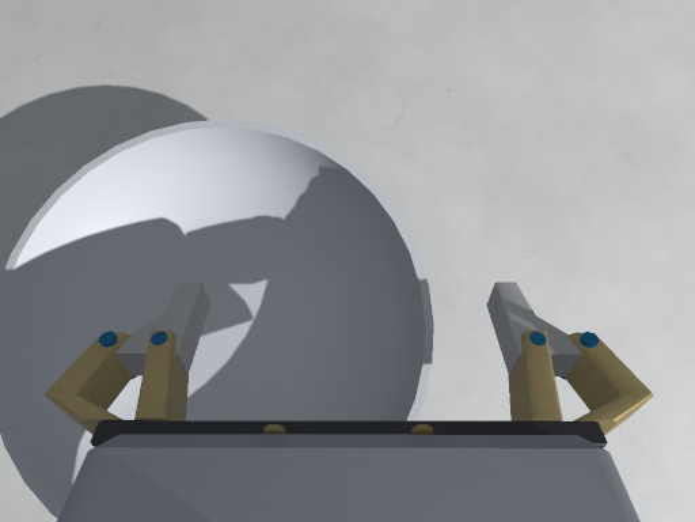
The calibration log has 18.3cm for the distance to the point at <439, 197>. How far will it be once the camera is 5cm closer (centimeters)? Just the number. 13.3
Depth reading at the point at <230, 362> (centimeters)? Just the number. 16.6
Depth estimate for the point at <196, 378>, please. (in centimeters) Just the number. 16.5
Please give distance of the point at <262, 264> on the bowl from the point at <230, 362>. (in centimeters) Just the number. 4.3
